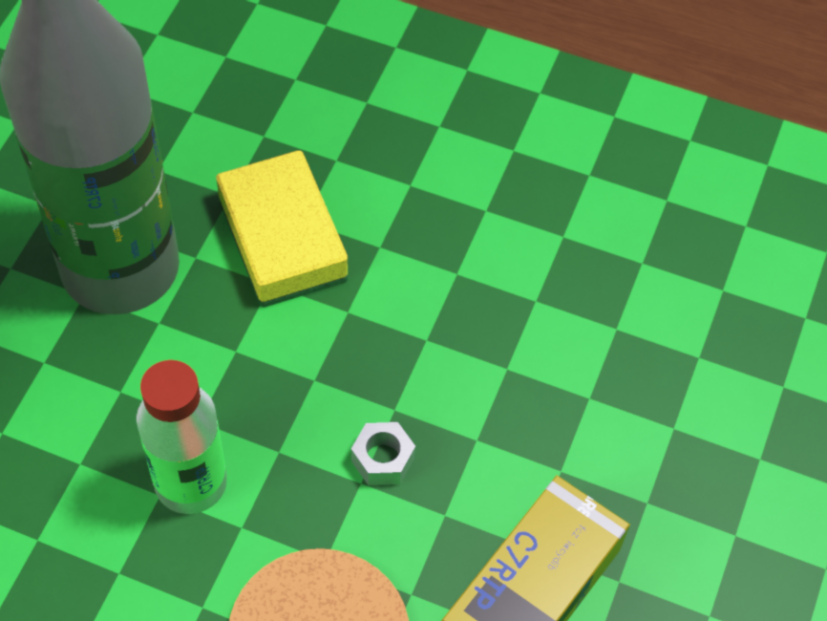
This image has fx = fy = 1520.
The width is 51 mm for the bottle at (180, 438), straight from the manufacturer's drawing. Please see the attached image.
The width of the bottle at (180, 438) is 51 mm.
